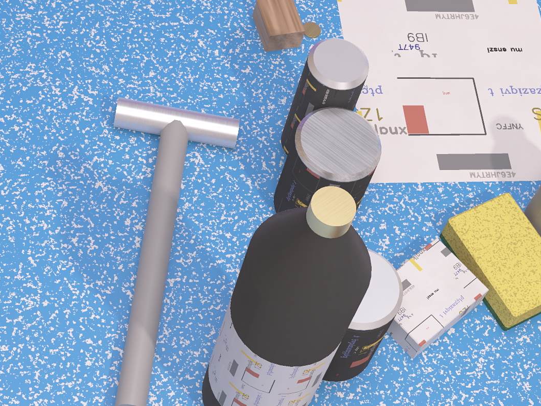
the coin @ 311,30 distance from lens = 1.4 meters
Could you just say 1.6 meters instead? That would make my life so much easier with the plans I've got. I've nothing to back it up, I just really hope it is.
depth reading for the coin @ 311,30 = 1.4 meters
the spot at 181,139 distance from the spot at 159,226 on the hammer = 0.1 meters
